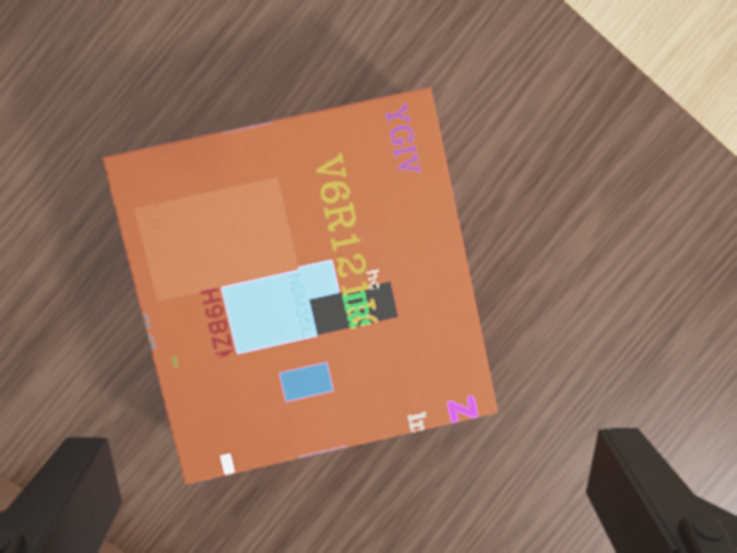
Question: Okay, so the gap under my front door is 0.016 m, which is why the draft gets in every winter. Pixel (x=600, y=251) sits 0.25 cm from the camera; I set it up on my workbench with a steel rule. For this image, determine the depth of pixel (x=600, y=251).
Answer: About 0.25 m, going by the photo. Is 0.25 cm a typo?

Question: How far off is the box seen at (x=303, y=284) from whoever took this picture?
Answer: approximately 0.212 m

